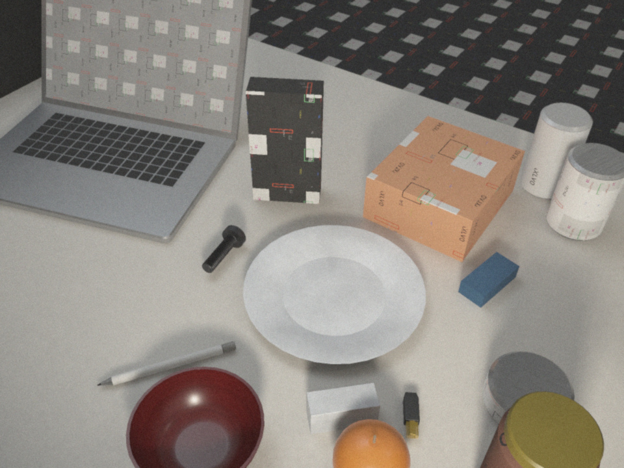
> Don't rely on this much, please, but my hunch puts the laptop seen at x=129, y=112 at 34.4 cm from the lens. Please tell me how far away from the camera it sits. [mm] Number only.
992
